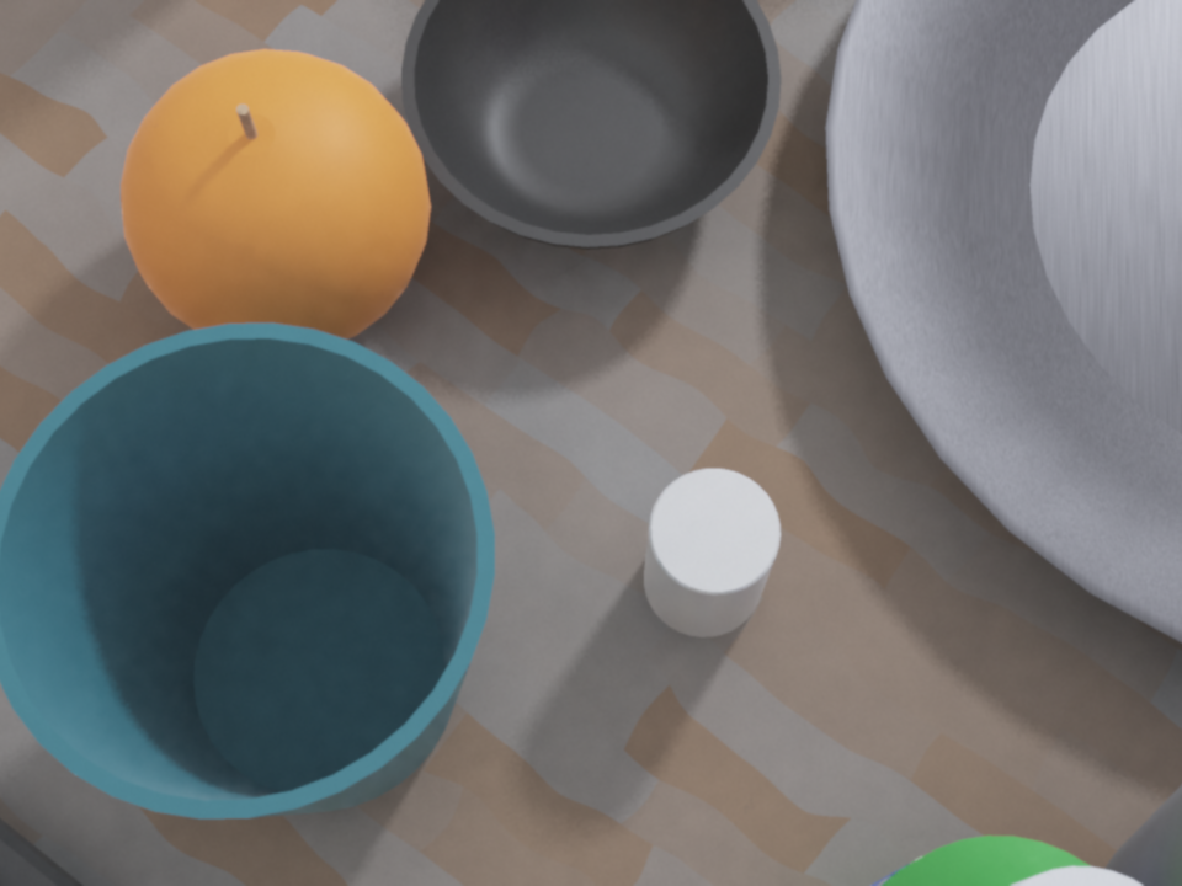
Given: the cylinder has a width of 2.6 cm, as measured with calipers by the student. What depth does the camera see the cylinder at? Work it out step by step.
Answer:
Physical size = 2.6 cm (your figure)
Edges: (647, 544), (772, 561)
Size in pixels = √((772 - 647)² + (561 - 544)²) = 126 px
Focal length ≈ 1720 px
Depth = focal length · physical size / size in pixels = 1720 · 2.6 / 126 = 35.5 cm
